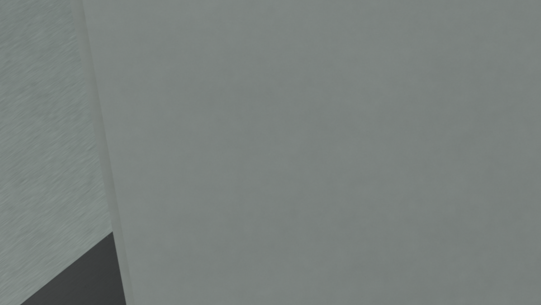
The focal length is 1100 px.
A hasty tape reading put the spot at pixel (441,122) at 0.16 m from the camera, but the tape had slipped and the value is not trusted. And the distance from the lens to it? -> 0.427 m.
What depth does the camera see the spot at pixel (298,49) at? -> 0.38 m.
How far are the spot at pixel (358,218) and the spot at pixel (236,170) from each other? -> 0.07 m.
